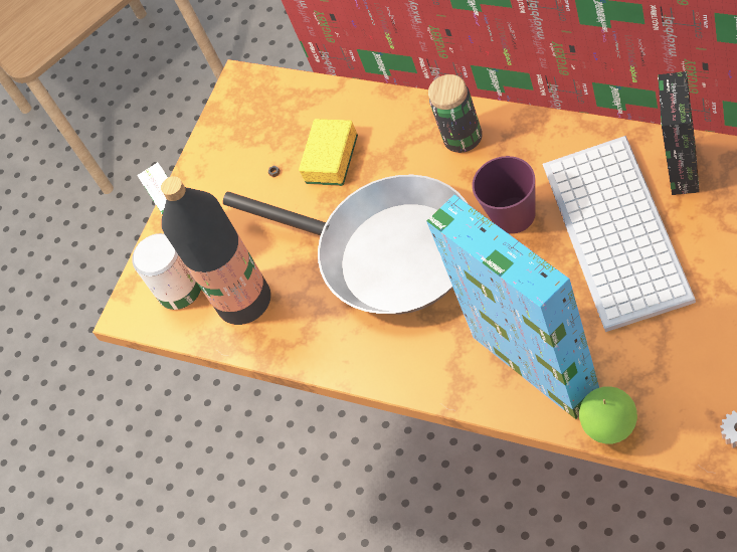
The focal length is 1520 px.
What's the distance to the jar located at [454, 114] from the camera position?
Roughly 2.25 metres

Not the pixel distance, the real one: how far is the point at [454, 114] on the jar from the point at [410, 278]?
Roughly 0.25 metres

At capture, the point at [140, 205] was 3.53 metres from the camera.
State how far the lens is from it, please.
3.53 metres

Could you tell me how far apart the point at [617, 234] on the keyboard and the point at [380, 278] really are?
Roughly 0.35 metres

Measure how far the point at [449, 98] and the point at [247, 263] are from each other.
Roughly 0.39 metres

